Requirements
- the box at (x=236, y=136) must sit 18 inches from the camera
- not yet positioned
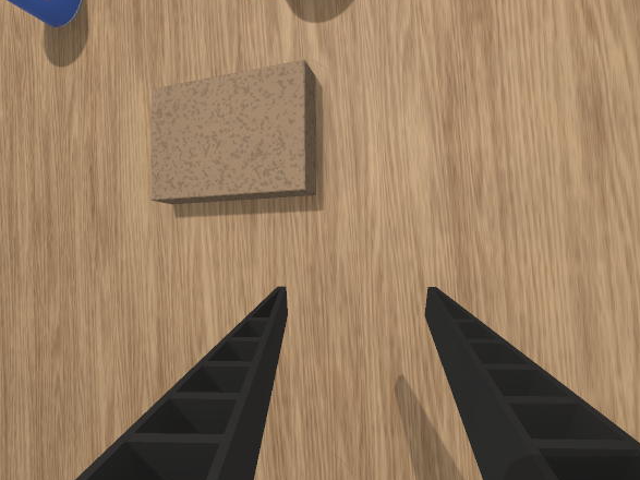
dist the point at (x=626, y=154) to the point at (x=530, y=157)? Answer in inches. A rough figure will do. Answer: Close to 2 inches.
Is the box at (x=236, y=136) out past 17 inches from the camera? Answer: No.
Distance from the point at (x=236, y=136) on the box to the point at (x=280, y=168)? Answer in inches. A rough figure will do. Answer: Around 2 inches.
